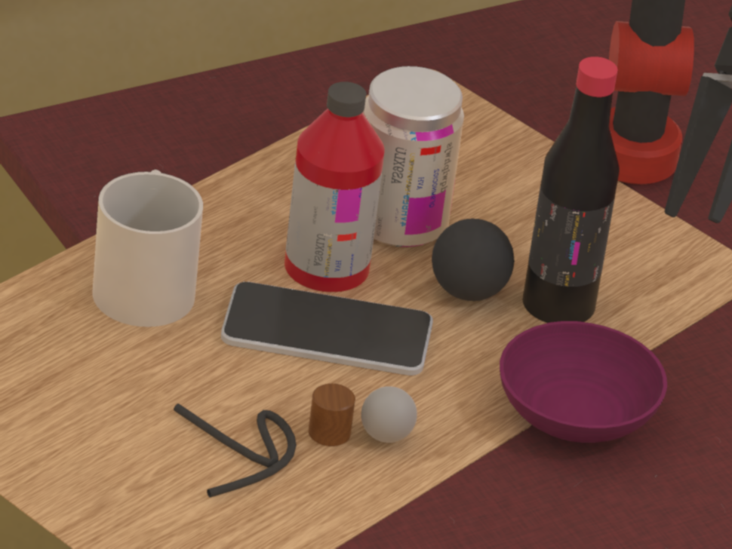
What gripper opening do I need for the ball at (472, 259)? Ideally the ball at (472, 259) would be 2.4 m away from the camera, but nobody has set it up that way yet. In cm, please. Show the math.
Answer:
Distance ~ 283.9 cm
Edge pixels: (432, 259), (514, 259)
Span in the image = 514 - 432 = 82 px
Focal length ~ 3550 px
Actual span = distance * span in the image / focal length = 283.9 * 82 / 3550 = 6.6 cm
